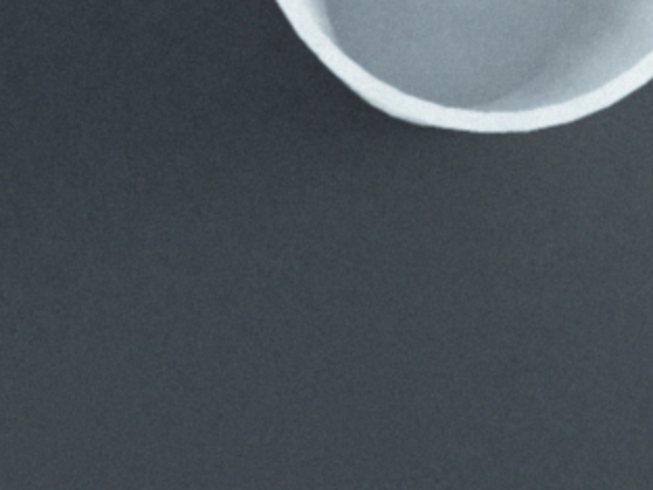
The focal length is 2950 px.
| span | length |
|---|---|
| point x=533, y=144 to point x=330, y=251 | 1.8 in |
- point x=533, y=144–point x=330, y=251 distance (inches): 1.8
